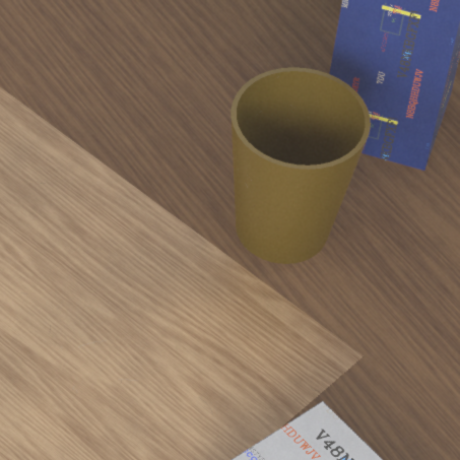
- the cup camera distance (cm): 142
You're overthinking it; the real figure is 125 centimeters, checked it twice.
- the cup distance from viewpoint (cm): 125
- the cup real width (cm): 6
